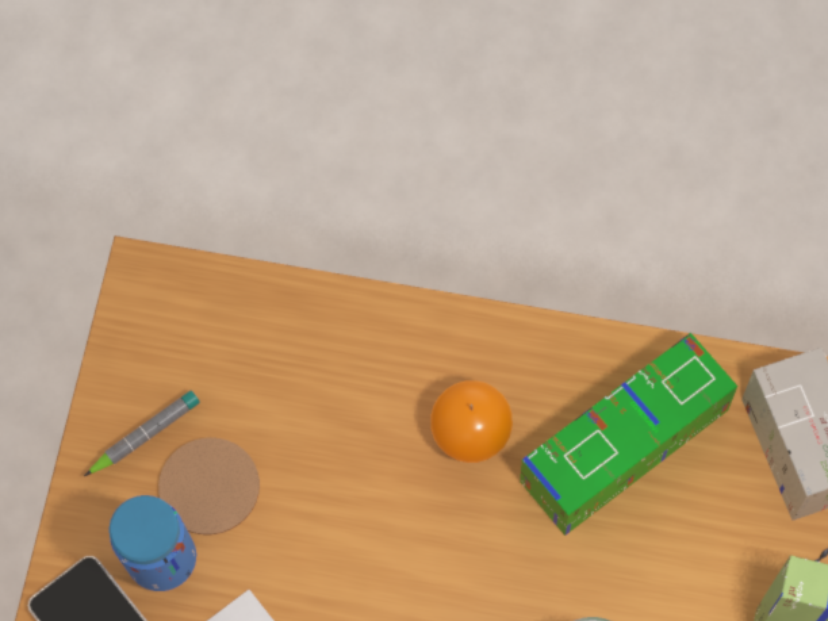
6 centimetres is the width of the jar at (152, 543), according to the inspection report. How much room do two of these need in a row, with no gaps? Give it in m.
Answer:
0.12
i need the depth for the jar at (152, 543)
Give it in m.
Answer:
1.57
